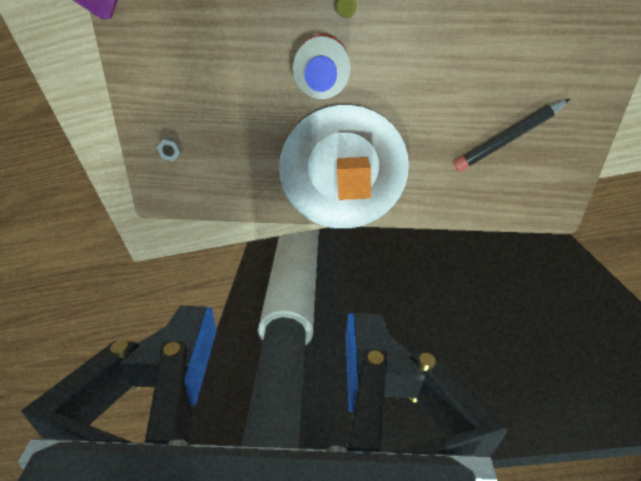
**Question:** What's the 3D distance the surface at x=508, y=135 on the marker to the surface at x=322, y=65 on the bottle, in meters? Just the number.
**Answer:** 0.266

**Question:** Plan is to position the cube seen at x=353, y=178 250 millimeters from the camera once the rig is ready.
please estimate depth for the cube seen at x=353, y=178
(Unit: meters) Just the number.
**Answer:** 0.494

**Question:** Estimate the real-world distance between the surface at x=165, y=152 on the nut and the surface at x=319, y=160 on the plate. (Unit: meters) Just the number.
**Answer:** 0.202

